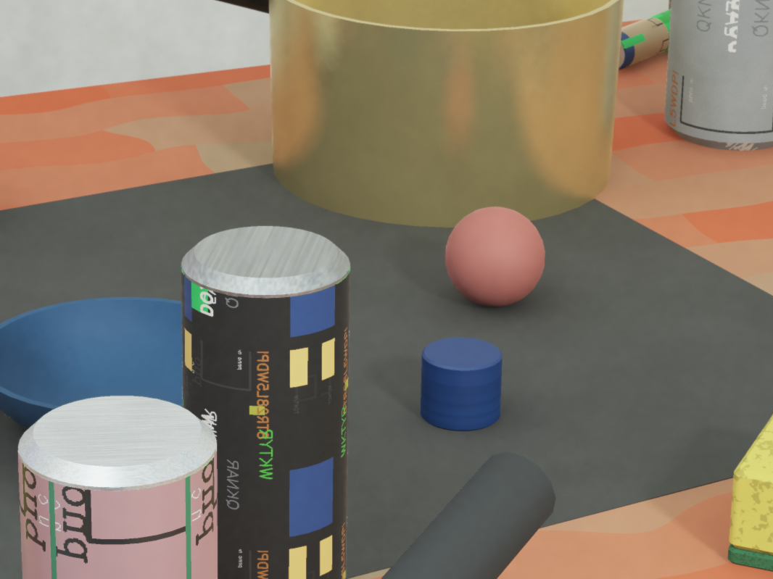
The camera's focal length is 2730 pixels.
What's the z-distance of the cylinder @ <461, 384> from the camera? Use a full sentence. Seen from the camera, the cylinder @ <461, 384> lies at a depth of 1.046 metres.
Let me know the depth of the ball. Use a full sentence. The camera is separated from the ball by 1.146 metres.
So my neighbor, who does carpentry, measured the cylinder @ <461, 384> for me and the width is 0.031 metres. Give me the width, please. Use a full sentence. The width across the cylinder @ <461, 384> works out to 0.031 metres.
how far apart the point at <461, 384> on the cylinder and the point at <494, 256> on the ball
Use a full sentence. A string stretched from the point at <461, 384> on the cylinder to the point at <494, 256> on the ball would measure 0.115 metres.
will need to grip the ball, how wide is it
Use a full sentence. The width across the ball works out to 0.042 metres.
